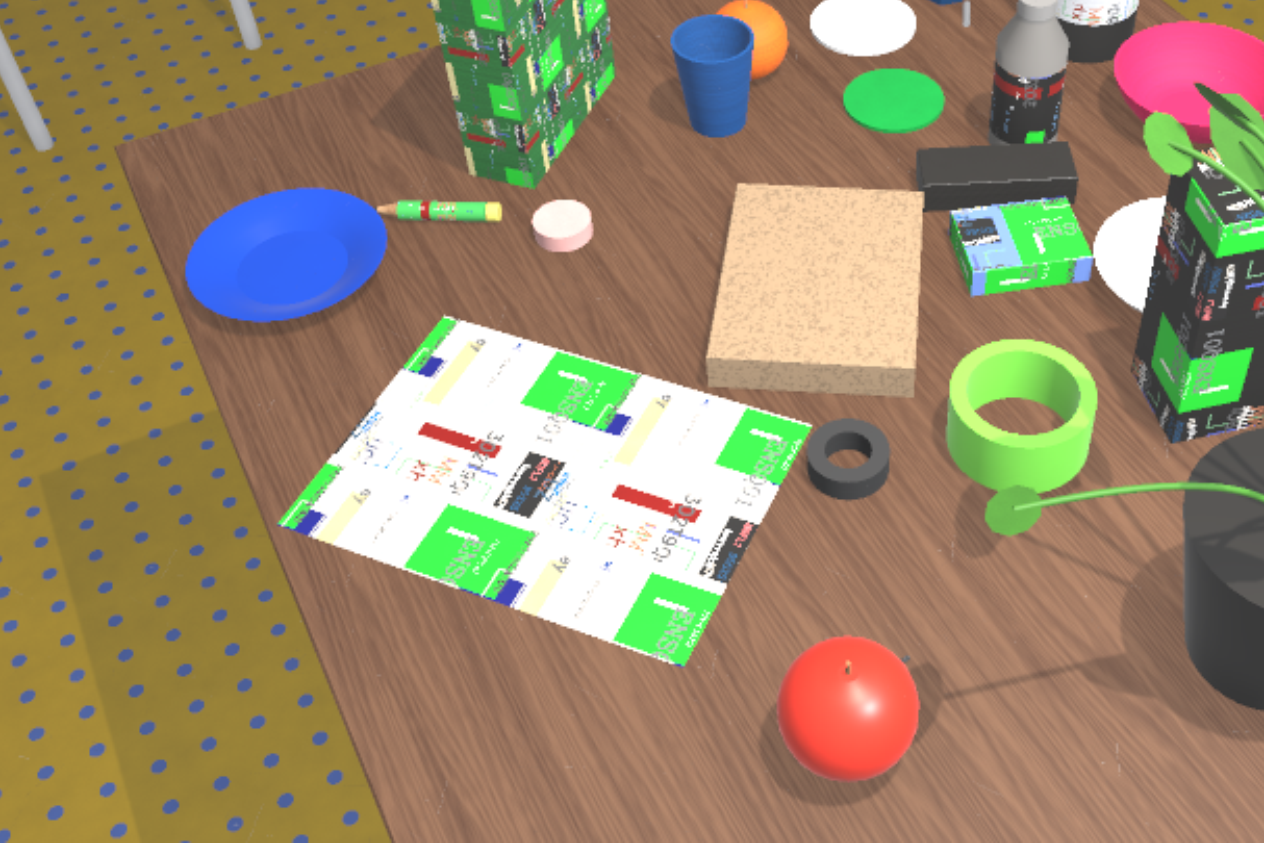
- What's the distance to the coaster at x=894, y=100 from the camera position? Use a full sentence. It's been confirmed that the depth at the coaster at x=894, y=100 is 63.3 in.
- The coaster at x=894, y=100 is at a depth of 63.3 in.
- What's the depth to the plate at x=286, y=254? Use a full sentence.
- The z-distance from the camera to the plate at x=286, y=254 is 57.1 in.
